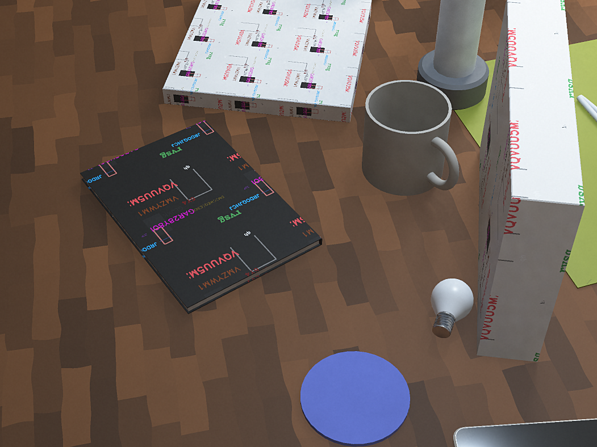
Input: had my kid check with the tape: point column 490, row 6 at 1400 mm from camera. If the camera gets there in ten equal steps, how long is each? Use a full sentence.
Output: Going by the figure you gave, it's 140 mm.
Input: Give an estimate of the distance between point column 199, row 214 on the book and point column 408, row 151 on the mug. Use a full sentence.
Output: A string stretched from point column 199, row 214 on the book to point column 408, row 151 on the mug would measure 252 mm.
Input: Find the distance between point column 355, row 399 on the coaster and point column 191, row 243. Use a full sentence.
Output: In the real scene, point column 355, row 399 on the coaster and point column 191, row 243 are separated by 270 mm, point to point.
